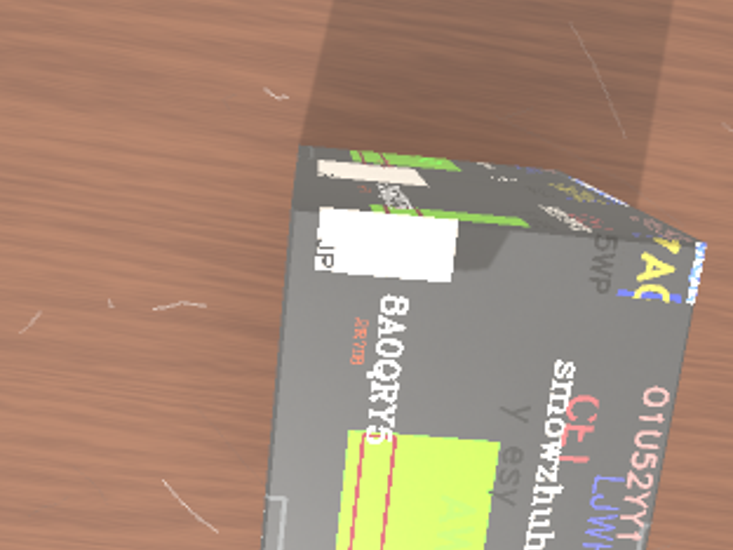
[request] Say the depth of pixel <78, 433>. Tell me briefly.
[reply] Roughly 0.239 meters.
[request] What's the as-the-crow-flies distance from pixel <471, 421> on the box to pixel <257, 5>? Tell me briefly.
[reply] approx 0.122 meters
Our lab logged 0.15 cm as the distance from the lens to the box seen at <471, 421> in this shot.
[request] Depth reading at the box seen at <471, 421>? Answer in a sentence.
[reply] I think there's been a mix-up: it looks like 0.148 meters, not 0.15 cm.
